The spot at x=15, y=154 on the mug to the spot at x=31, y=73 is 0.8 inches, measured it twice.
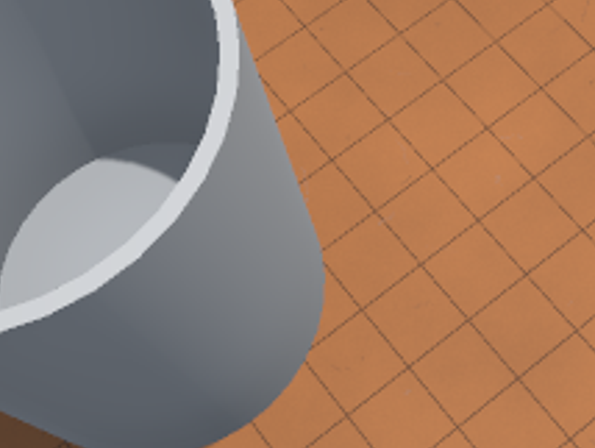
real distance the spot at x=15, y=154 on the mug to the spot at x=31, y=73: 0.8 inches
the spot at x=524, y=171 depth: 7.8 inches
